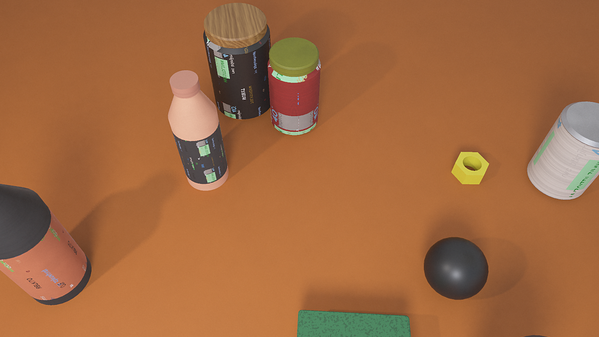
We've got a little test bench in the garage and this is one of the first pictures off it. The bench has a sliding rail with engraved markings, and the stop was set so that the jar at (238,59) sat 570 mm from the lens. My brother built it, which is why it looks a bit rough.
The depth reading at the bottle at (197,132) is 502 mm.
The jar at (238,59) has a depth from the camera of 570 mm.
